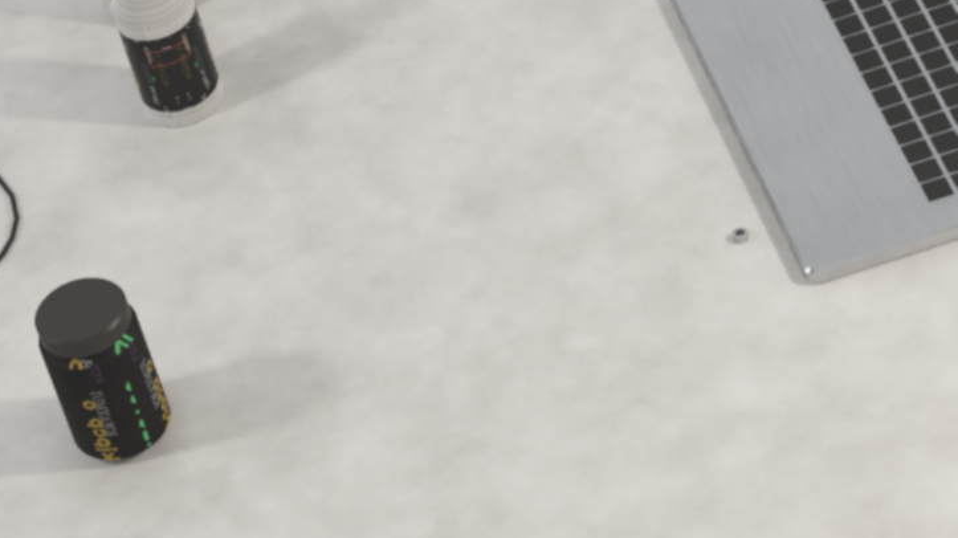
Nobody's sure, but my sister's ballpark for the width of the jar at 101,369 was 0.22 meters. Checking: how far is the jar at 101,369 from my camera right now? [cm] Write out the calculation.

Actual span ≈ 6.2 cm
Edges: (53, 385), (148, 351)
Apparent span = sqrt((148 - 53)^2 + (385 - 351)^2) = 101 px
Focal length ≈ 4230 px
Distance from the camera = focal length * actual span / apparent span = 4230 * 6.2 / 101 = 259.7 cm
